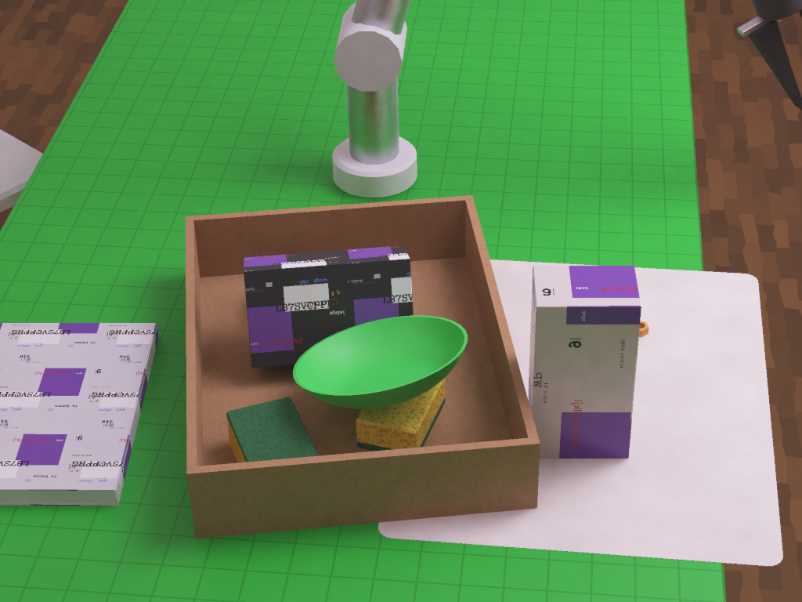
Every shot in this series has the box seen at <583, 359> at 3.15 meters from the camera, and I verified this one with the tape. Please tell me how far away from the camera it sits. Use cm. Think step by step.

Depth = 315.0 cm (your figure)
So the depth is 315.0 cm.
